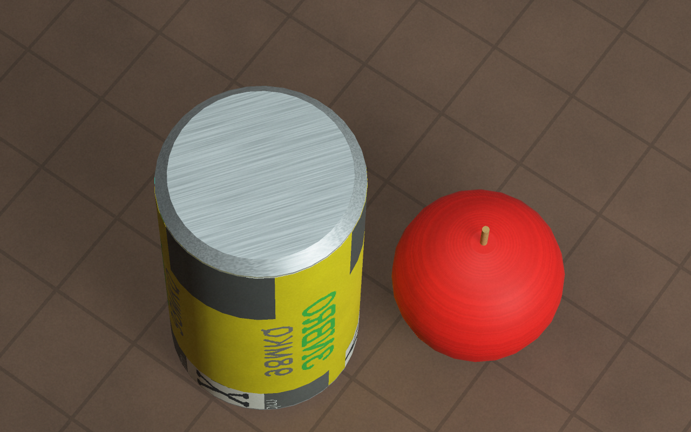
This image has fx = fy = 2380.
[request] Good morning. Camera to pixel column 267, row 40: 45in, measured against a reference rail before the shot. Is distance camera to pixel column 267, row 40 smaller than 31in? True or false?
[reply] false
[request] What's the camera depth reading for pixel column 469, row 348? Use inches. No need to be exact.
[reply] 41in
